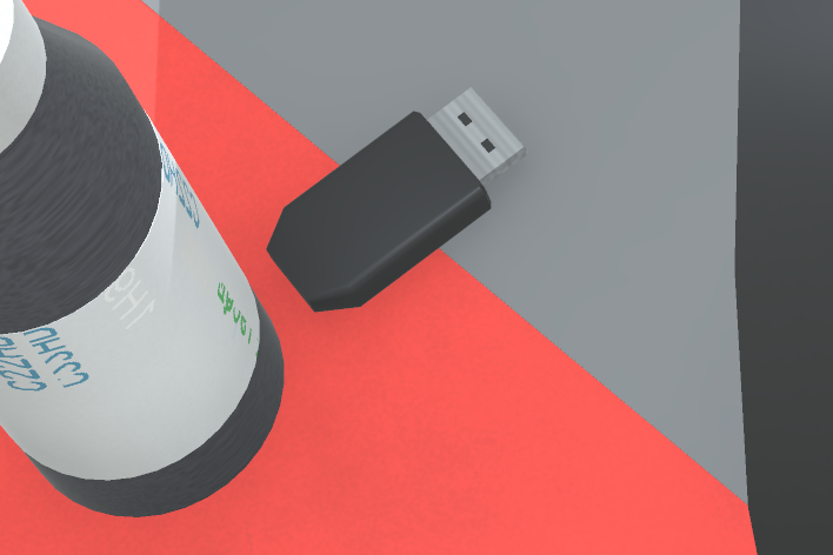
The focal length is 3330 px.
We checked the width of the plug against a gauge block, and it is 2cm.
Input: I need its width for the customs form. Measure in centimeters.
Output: 2cm
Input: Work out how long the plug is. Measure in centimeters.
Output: 4.1cm
